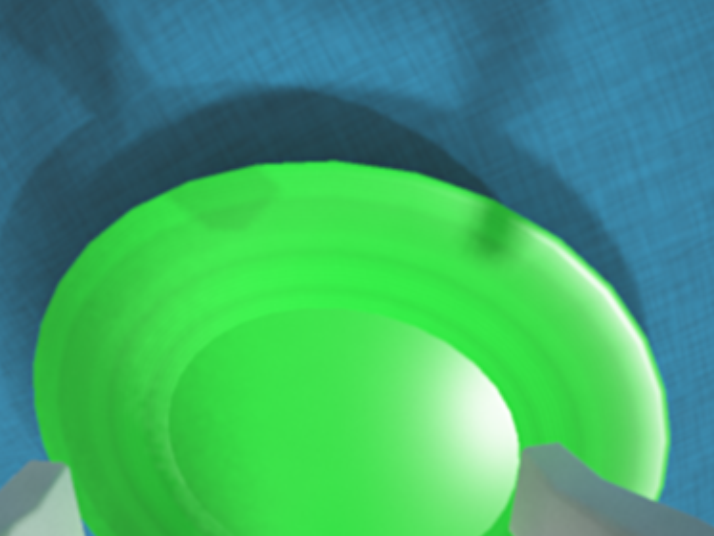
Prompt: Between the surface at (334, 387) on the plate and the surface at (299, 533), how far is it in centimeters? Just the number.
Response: 7.7

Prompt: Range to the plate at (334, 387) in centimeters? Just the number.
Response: 18.2

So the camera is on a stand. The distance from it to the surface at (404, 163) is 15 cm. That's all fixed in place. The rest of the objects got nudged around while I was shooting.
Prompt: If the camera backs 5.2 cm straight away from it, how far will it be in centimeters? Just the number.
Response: 20.2

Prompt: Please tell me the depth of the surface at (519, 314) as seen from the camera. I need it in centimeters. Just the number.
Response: 14.8

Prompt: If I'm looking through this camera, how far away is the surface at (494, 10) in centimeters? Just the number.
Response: 13.2

